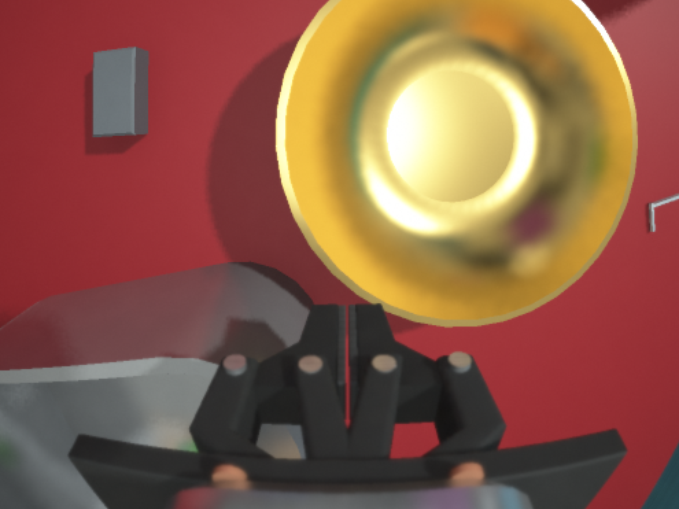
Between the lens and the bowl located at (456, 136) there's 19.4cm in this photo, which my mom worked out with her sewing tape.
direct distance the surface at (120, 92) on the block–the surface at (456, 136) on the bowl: 16.1cm
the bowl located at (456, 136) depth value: 19.4cm
